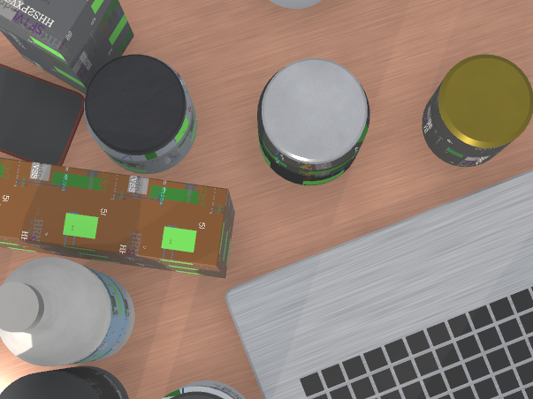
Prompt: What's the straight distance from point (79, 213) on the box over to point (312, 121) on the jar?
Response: Approximately 7.5 inches

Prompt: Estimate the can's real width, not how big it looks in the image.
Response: Approximately 2.8 inches

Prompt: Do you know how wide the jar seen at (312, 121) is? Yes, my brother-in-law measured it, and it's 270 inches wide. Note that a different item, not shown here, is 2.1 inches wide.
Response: I think there's been a mix-up: it looks like 3.4 inches, not 270 inches.

